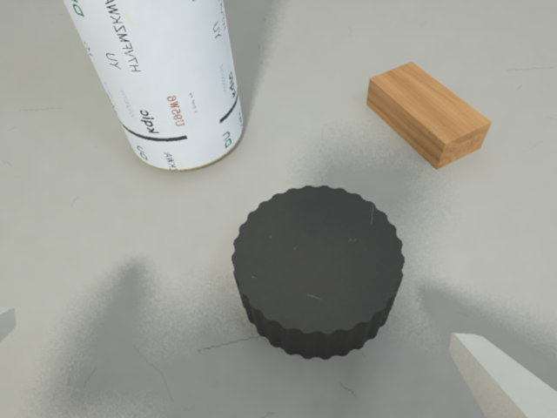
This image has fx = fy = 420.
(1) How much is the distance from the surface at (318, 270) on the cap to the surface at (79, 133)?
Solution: 148 mm
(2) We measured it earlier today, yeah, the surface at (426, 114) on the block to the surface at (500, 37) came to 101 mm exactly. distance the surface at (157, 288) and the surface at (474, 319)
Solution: 111 mm
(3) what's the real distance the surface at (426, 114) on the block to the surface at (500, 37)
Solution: 101 mm
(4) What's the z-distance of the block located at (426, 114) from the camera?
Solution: 179 mm
